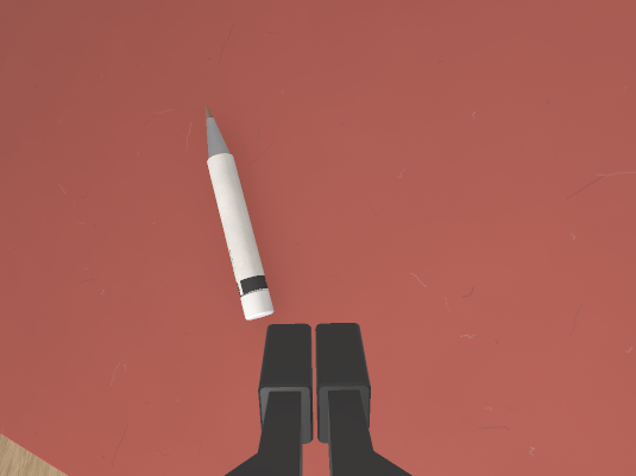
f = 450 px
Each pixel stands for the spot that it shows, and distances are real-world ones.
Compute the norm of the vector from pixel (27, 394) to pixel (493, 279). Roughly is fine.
0.35 m

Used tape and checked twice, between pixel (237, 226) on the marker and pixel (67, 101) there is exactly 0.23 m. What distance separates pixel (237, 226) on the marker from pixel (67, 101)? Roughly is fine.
0.23 m

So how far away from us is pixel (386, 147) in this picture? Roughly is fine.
0.29 m

